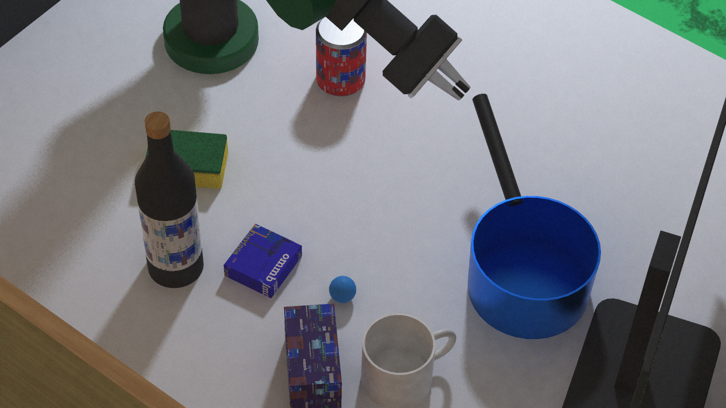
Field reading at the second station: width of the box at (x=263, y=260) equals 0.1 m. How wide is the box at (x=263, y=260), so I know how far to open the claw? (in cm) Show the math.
Physical size = 10.0 cm (from the question)
There's nothing to calculate: the width is 10.0 cm.
